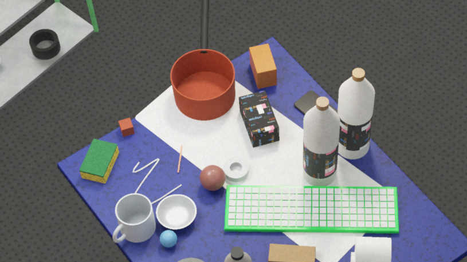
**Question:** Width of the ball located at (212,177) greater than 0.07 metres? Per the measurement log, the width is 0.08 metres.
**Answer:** yes

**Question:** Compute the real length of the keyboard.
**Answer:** 0.53 metres

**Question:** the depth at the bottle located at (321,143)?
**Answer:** 3.2 metres

